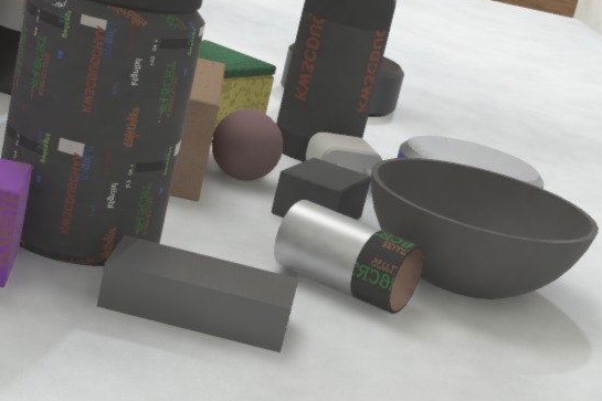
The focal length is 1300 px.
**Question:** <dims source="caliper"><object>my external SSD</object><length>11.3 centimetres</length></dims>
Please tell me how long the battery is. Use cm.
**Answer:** roughly 6.8 cm

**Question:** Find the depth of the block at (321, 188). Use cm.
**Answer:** roughly 66.5 cm

